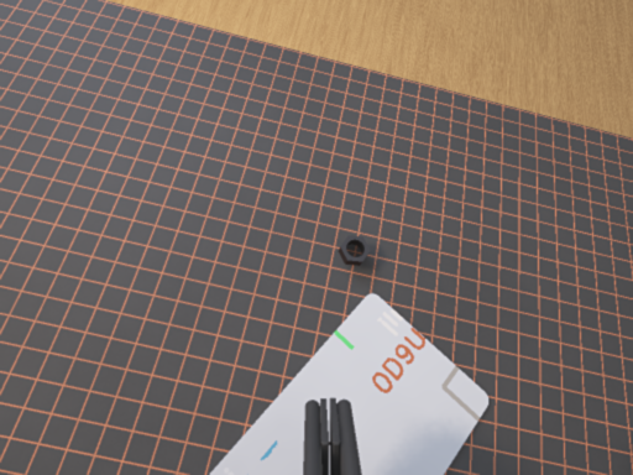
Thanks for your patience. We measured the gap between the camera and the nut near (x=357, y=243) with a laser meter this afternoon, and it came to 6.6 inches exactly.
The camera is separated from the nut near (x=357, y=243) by 6.6 inches.
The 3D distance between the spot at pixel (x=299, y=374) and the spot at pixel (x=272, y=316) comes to 0.9 inches.
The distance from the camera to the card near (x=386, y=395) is 5.9 inches.
